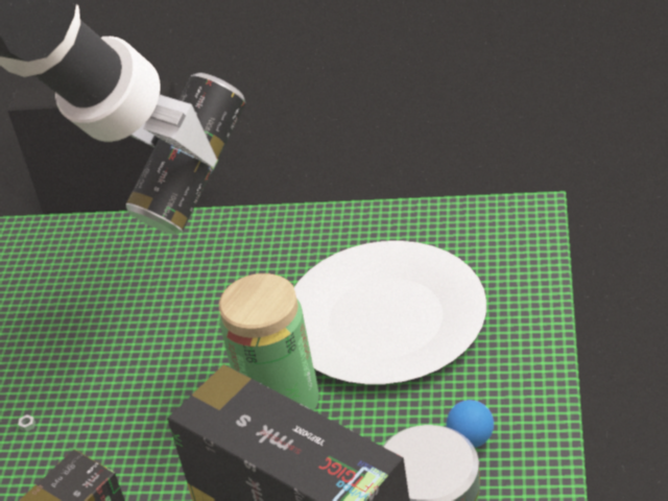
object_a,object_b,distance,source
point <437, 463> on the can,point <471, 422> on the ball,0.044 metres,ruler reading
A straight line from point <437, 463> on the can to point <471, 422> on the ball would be 0.044 metres long.
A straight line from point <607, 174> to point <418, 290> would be 1.424 metres long.
